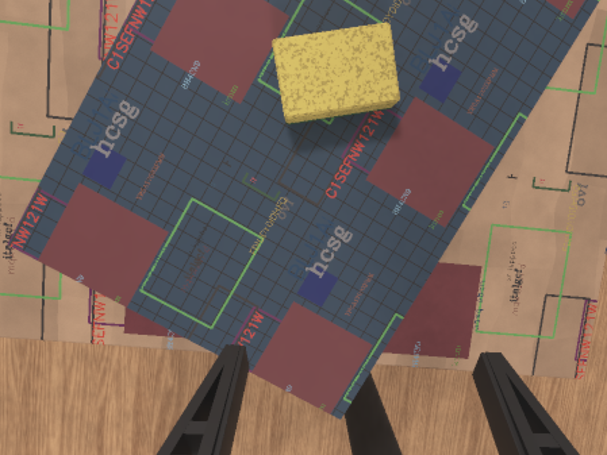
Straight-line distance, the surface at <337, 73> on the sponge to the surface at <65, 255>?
The 3D distance between the surface at <337, 73> on the sponge and the surface at <65, 255> comes to 31.5 centimetres.
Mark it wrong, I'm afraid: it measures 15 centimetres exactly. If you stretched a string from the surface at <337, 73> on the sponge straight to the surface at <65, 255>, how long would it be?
The vector from the surface at <337, 73> on the sponge to the surface at <65, 255> has a length of 15 centimetres.
